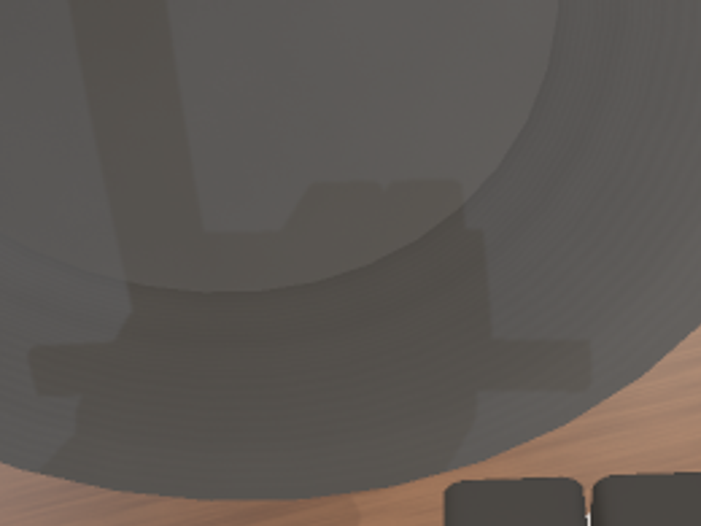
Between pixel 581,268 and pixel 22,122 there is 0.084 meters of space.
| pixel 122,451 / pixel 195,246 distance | 0.04 meters |
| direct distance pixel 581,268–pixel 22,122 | 0.084 meters |
